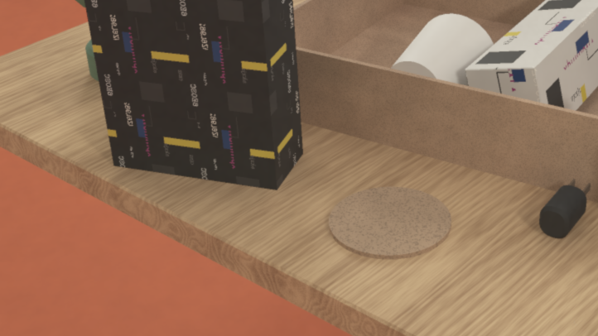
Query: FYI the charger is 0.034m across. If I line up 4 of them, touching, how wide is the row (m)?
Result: 0.136m
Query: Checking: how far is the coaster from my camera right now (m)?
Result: about 1.019m
